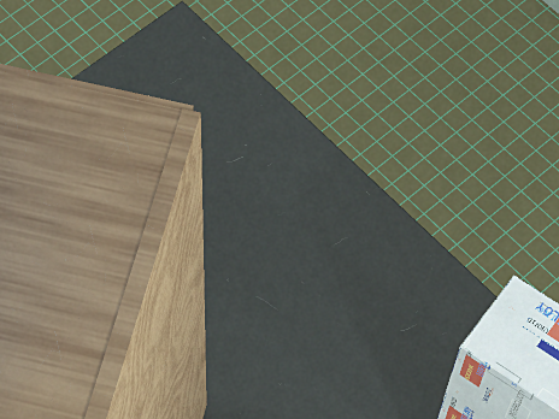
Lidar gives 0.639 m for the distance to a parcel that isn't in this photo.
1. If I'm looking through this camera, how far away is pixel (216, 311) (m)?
1.235 m from the camera.
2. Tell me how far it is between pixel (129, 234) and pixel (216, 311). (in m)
About 0.426 m, straight-line.
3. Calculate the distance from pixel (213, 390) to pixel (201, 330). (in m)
About 0.148 m, straight-line.
